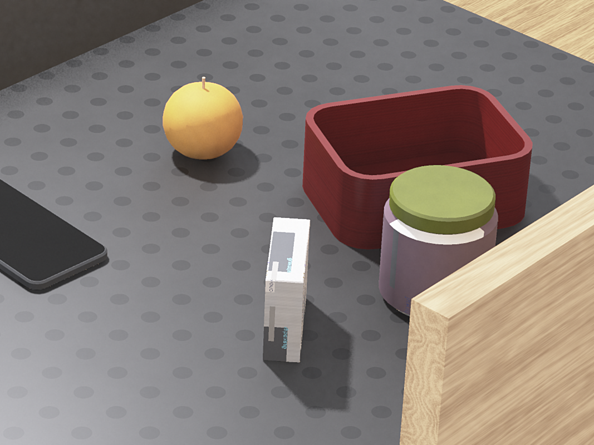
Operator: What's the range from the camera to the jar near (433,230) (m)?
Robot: 1.63 m
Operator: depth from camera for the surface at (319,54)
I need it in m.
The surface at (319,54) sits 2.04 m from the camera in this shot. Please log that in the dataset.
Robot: 2.04 m
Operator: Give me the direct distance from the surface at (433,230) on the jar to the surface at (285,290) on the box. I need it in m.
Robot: 0.12 m
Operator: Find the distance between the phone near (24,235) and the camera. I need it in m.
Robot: 1.75 m
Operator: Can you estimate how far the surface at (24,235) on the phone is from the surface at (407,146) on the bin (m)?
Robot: 0.34 m
